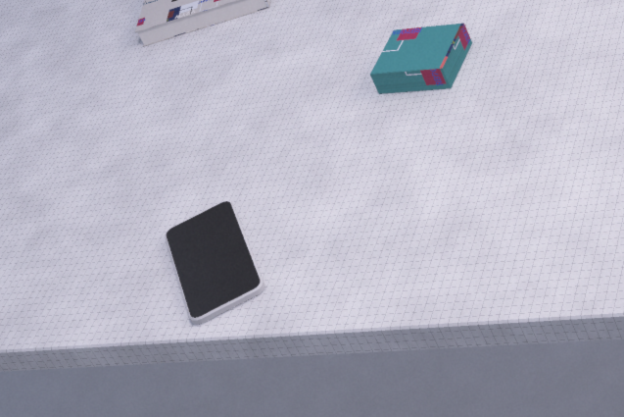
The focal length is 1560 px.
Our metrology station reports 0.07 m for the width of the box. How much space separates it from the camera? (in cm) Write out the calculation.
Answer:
True size = 7.0 cm (as stated)
Edge pixels: (376, 62), (465, 55)
Apparent size = sqrt((465 - 376)^2 + (62 - 55)^2) = 89 px
Distance = focal length * true size / apparent size = 1560 * 7.0 / 89 = 122.7 cm
